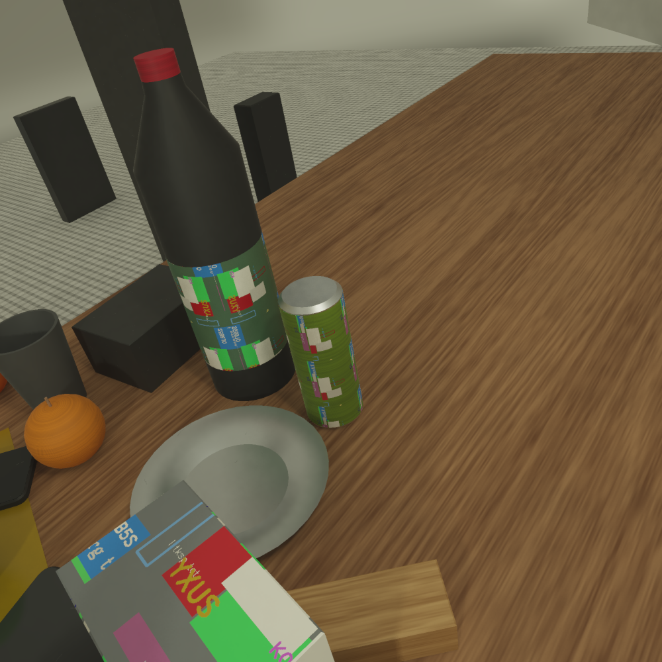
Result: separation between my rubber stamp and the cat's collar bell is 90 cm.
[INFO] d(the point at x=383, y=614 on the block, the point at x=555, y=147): 82 cm.
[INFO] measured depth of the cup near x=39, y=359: 55 cm.
